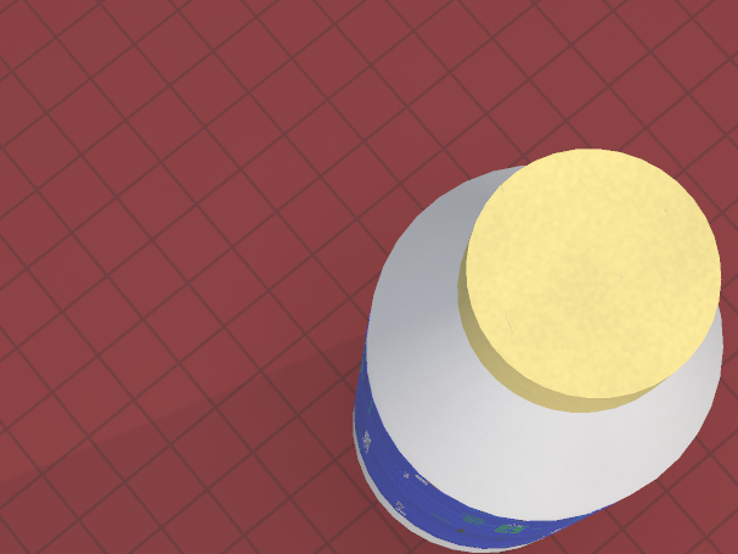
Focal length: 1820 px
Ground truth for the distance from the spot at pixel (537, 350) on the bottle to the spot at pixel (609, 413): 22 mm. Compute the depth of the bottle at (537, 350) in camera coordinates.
The camera is 200 mm from the bottle at (537, 350).
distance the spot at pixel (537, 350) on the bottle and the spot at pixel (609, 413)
According to the information above, 22 mm.
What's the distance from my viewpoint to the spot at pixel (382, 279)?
That's 242 mm.
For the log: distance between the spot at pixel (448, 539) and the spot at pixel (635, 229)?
It comes to 121 mm.
